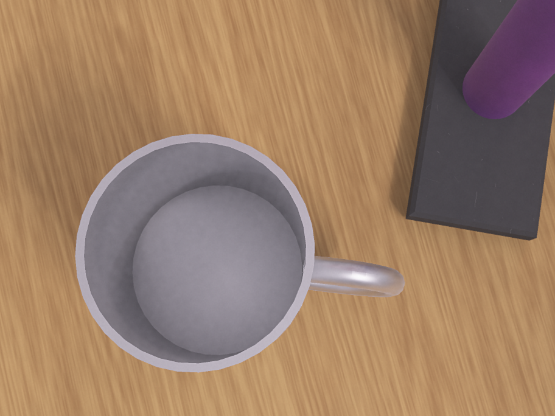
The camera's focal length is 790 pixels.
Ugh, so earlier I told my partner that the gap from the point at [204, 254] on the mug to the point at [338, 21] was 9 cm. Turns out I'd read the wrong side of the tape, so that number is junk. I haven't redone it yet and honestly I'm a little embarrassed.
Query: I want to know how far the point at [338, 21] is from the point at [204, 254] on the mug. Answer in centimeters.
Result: 12.8
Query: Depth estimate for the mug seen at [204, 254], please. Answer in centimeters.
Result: 35.9
